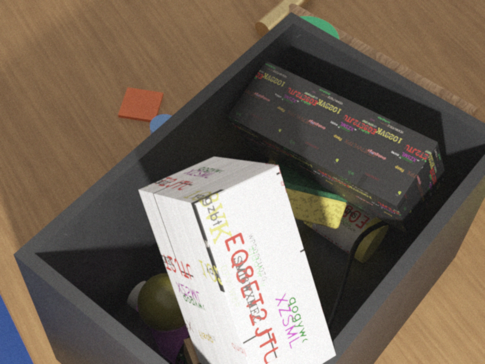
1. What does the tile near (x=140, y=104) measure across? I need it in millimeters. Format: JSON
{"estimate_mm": 49}
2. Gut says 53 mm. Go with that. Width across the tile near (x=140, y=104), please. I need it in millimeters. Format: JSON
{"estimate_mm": 49}
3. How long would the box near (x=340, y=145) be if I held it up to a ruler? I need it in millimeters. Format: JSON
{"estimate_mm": 211}
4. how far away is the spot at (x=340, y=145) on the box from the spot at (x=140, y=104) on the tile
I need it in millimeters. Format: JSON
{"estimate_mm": 373}
